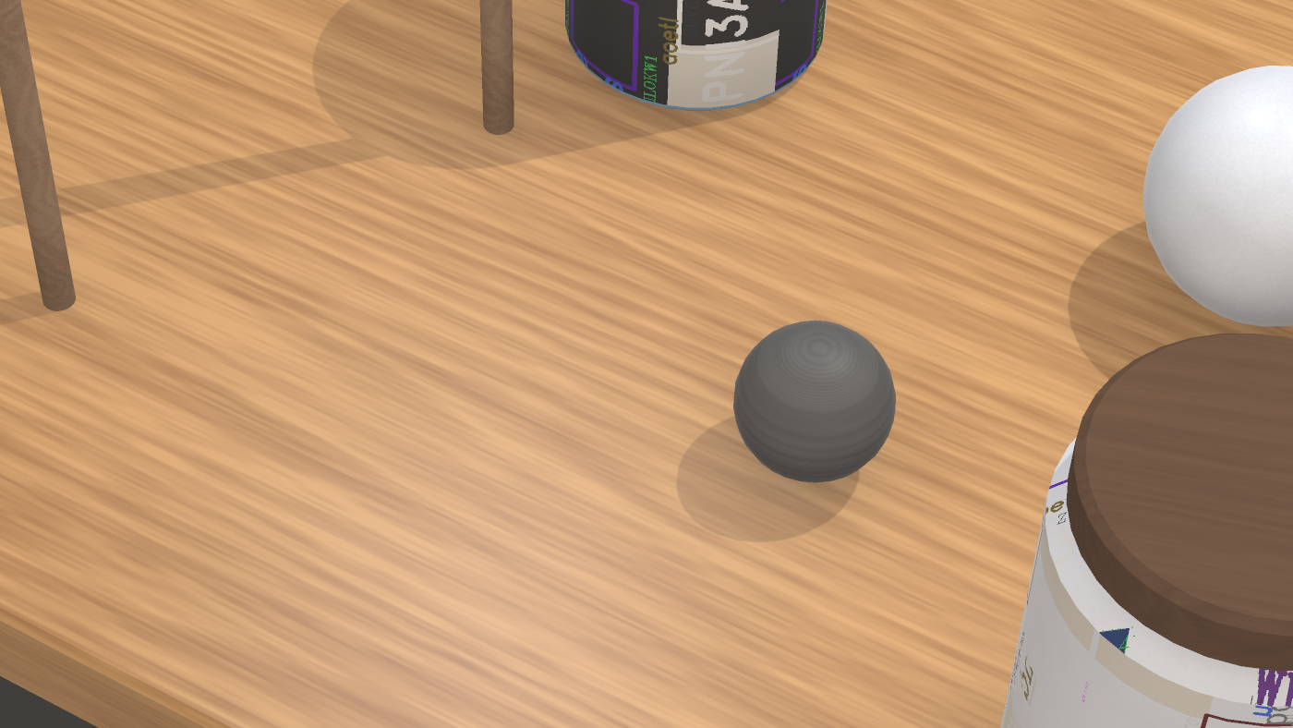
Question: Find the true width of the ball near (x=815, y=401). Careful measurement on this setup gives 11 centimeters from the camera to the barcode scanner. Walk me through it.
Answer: Depth ≈ 69.8 cm
Edge pixels: (736, 421), (893, 382)
Size in the image = sqrt((893 - 736)^2 + (421 - 382)^2) = 162 px
Focal length ≈ 2880 px
Real size = depth * size in the image / focal length = 69.8 * 162 / 2880 = 3.9 cm
